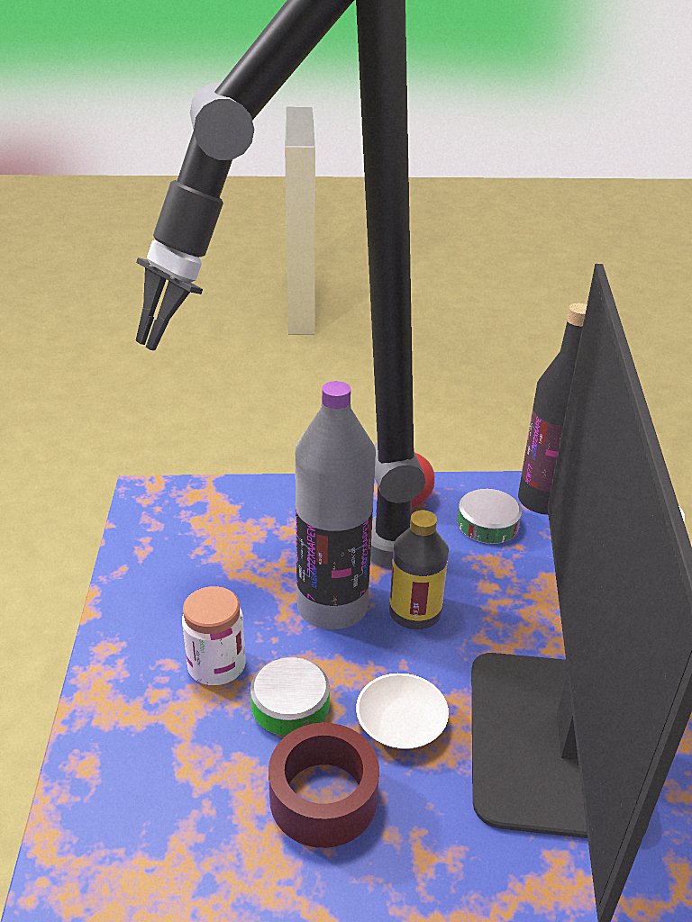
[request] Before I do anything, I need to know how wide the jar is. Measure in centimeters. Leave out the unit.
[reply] 6.4
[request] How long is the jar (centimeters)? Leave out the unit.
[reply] 10.9
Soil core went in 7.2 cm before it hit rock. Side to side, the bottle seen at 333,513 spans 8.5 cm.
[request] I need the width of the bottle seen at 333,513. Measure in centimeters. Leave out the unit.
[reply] 8.5
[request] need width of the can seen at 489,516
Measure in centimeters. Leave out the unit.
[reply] 8.3
